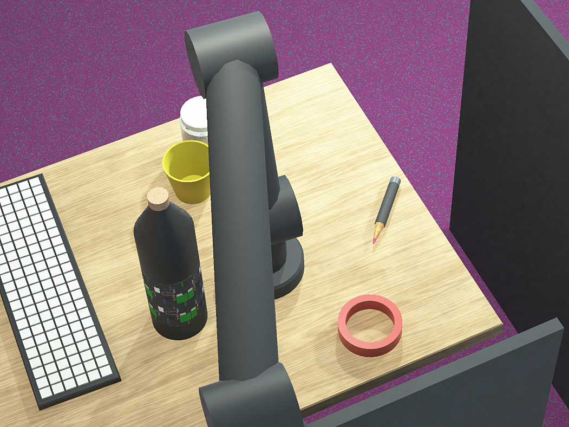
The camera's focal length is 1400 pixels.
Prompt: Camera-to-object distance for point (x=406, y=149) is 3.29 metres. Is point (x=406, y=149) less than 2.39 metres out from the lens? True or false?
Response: False

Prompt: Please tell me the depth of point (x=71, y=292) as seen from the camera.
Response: ~2.22 metres

